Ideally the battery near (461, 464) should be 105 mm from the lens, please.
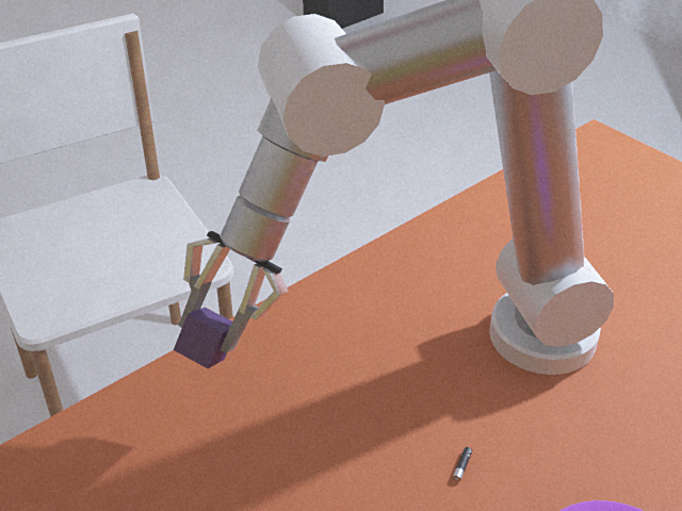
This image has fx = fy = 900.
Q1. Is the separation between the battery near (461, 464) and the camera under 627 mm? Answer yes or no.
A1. No.

